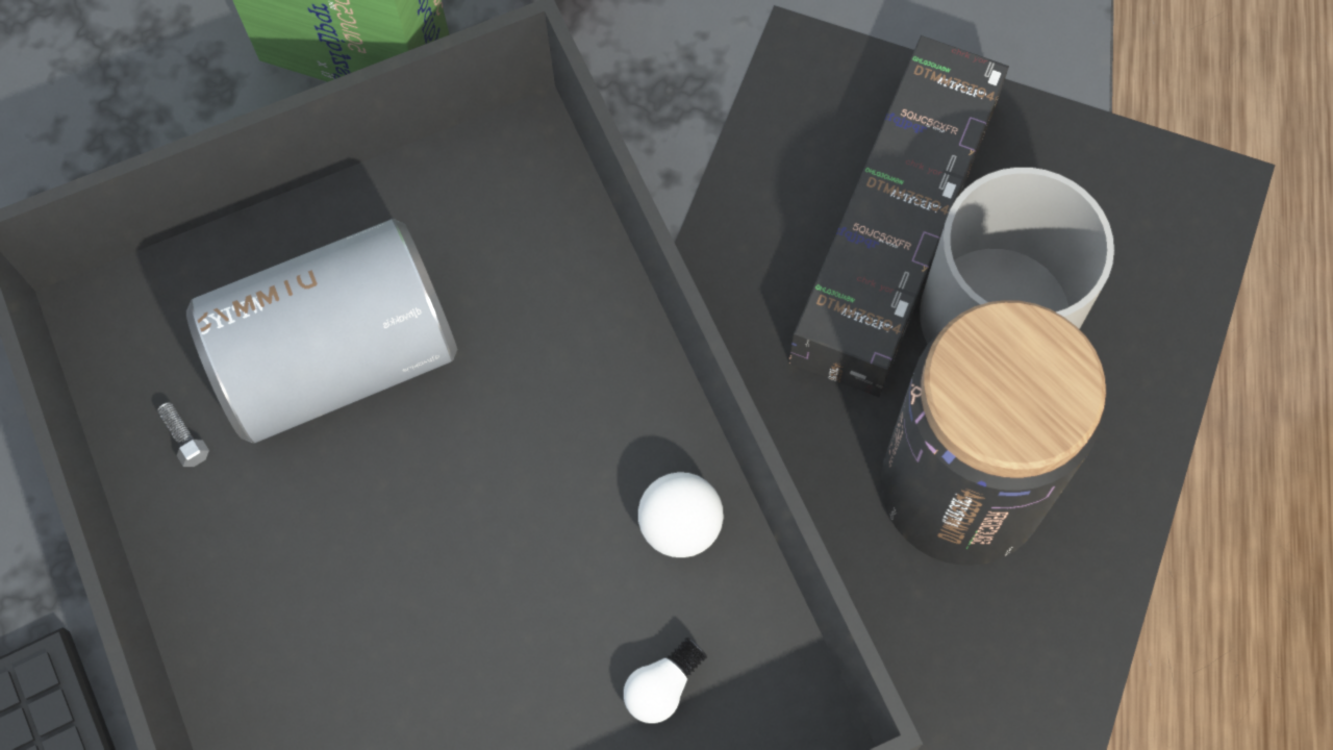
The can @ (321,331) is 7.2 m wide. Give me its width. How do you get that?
7.2 m can't be right, so I'll go by the picture.
Depth: about 80.7 cm
Opposite edges: (290, 259), (349, 403)
Span in pixels = sqrt((349 - 290)^2 + (403 - 259)^2) = 156 px
Focal length: about 1720 px
Real span = depth * span in pixels / focal length = 80.7 * 156 / 1720 = 7.3 cm
